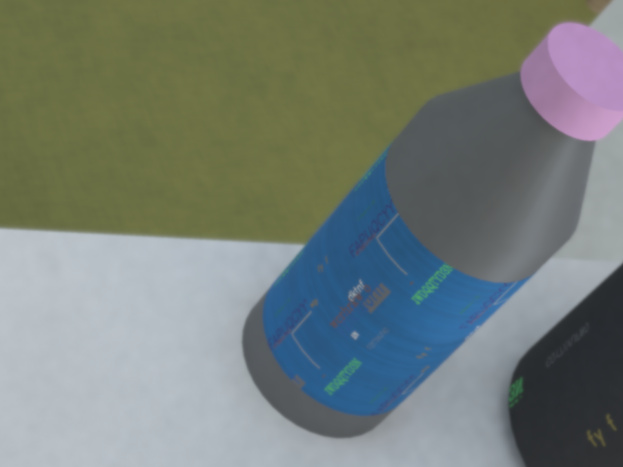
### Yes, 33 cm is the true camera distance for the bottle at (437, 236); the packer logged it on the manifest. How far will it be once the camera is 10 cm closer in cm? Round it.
23 cm

